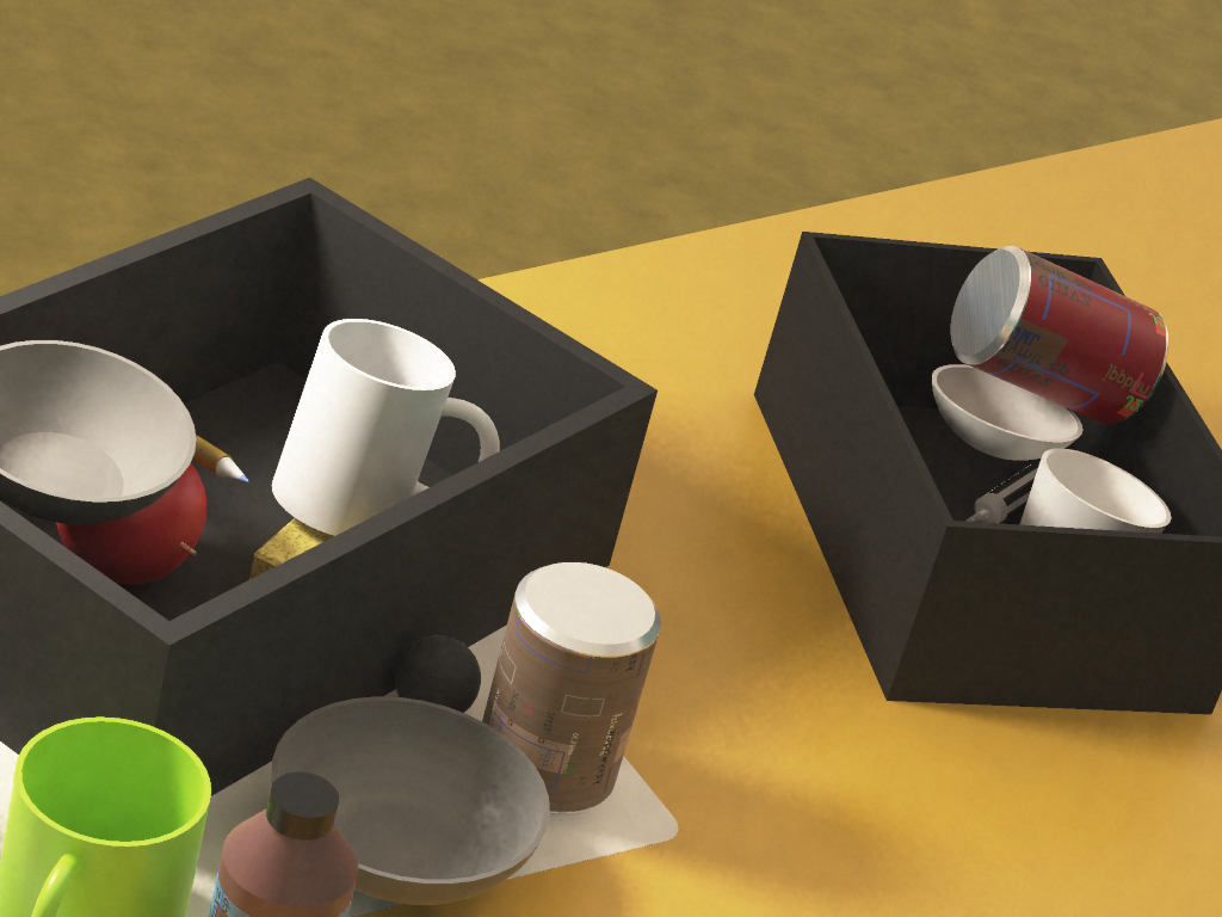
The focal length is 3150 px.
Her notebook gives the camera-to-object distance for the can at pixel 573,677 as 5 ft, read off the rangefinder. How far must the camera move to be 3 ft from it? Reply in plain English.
That would be 2 ft.
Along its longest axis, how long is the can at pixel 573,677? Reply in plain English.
The true length of the can at pixel 573,677, not its pixel size, is 0.4 ft.
